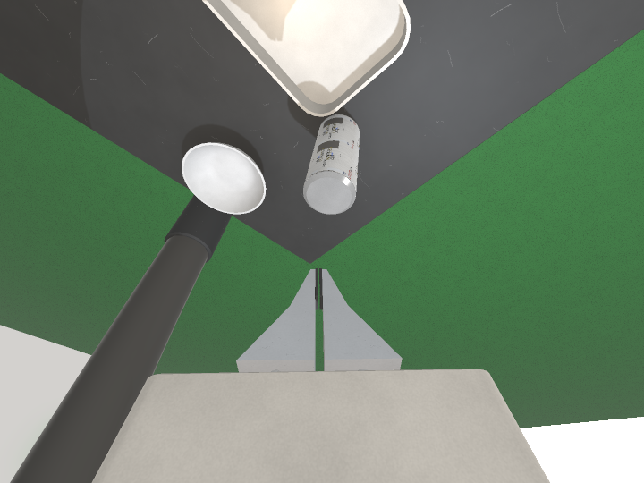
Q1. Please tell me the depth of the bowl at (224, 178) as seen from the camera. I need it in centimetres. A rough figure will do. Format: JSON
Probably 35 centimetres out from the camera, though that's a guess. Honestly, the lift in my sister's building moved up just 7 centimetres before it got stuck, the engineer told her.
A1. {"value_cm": 46}

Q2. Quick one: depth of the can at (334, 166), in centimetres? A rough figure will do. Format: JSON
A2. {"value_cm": 28}

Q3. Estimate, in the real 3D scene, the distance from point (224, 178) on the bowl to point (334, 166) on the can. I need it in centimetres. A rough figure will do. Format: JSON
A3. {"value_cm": 24}

